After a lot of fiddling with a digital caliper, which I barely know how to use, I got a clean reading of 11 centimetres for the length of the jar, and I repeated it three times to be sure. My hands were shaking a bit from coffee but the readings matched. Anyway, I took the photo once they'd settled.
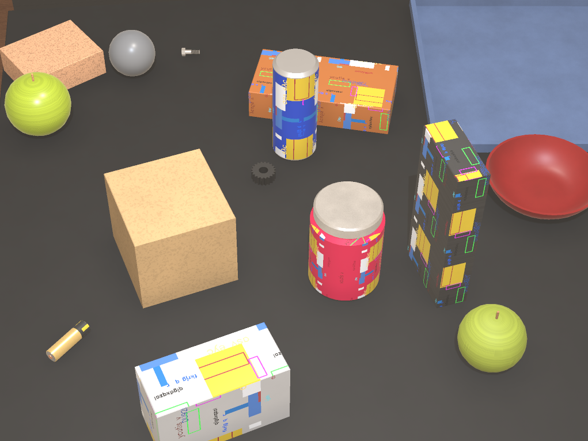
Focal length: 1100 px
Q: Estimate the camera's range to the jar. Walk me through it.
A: Real span = 11.0 cm (from the question)
Endpoints: (344, 300), (349, 181)
Apparent span = sqrt((349 - 344)^2 + (300 - 181)^2) = 119 px
Depth = focal length * real span / apparent span = 1100 * 11.0 / 119 = 101.7 cm
